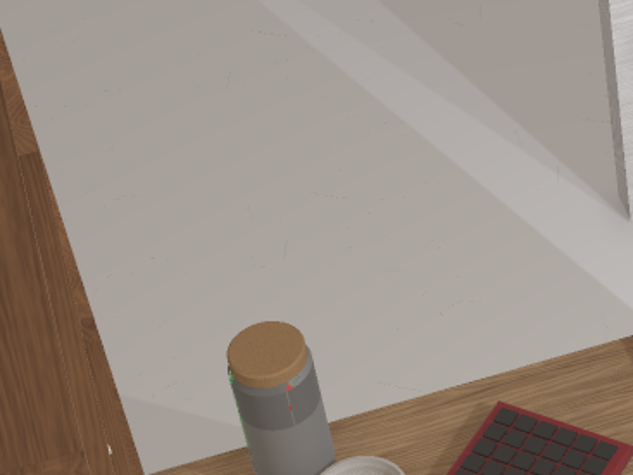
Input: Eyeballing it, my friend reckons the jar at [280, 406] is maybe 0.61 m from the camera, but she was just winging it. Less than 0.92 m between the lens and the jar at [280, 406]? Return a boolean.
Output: false
